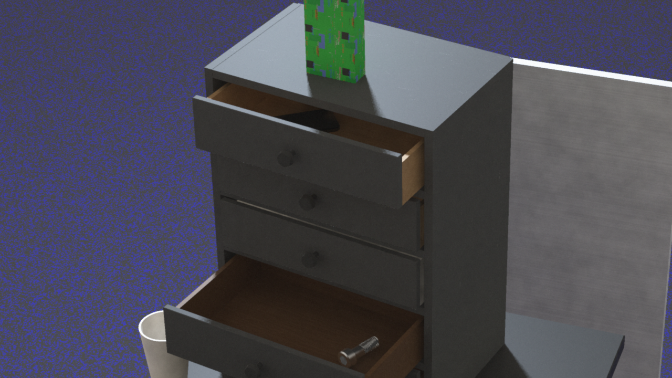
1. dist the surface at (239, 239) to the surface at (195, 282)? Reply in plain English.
Around 6.6 ft.
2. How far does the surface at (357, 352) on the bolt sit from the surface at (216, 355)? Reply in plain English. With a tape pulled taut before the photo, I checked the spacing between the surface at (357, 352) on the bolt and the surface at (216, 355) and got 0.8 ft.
The answer is 0.8 ft.
